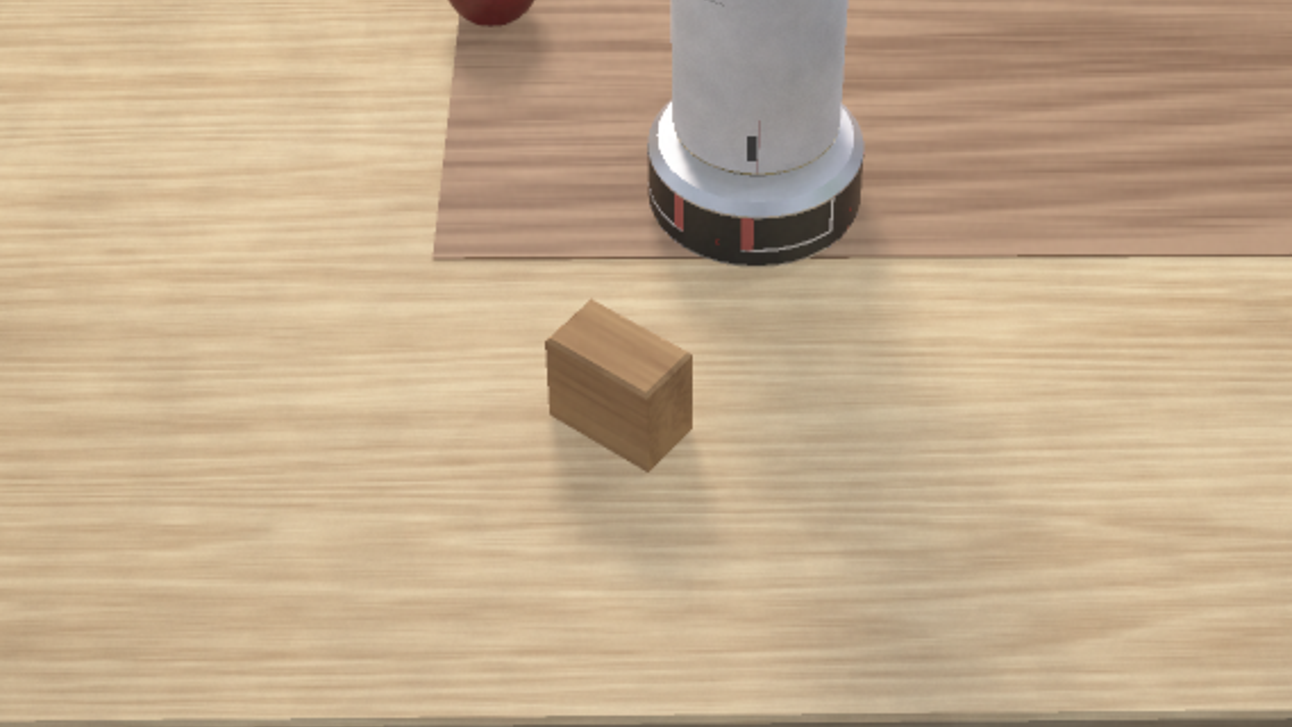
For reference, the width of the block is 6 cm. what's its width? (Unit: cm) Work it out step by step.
Actual size = 6.0 cm (from the question)
So the width is 6.0 cm.
